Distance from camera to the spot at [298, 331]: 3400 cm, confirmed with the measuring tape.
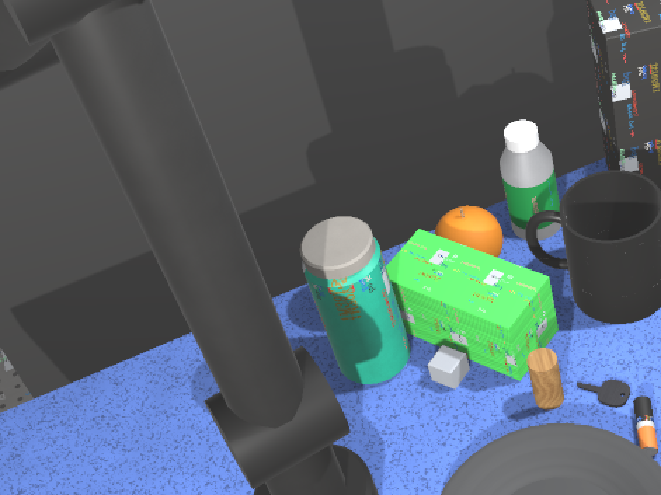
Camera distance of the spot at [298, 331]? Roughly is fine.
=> That 3400 cm doesn't fit this picture. I'd estimate 118 cm.
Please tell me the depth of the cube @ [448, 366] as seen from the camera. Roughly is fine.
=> Roughly 107 cm from the viewpoint.
